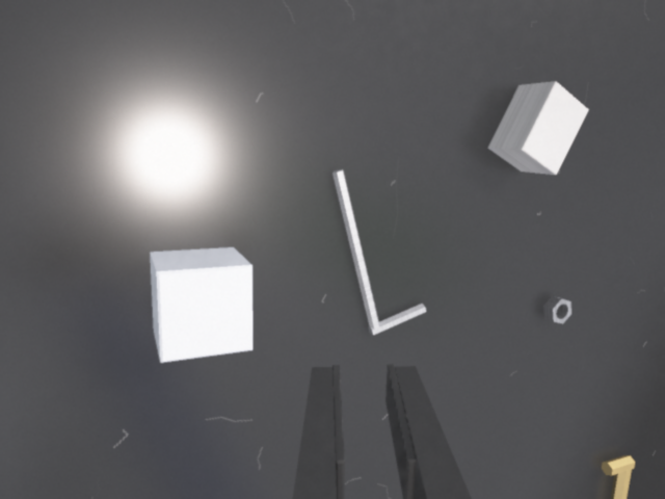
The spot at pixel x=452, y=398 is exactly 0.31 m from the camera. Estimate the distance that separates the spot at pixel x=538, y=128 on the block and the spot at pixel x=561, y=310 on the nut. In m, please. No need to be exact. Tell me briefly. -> Straight line: 0.13 m.
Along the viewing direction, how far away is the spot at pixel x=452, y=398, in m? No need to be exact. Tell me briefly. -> 0.31 m.
